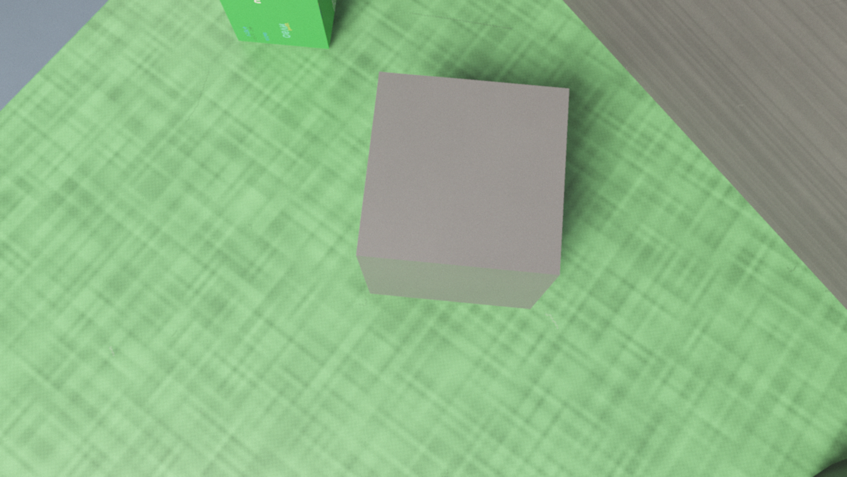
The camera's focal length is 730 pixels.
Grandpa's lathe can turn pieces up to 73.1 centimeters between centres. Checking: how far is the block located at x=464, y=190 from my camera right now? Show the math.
Actual size ≈ 5.9 cm
Endpoints: (364, 182), (563, 200)
Size in the image = √((563 − 364)² + (200 − 182)²) = 200 px
Depth = focal length × actual size ÷ size in the image = 730 × 5.9 ÷ 200 = 21.5 cm
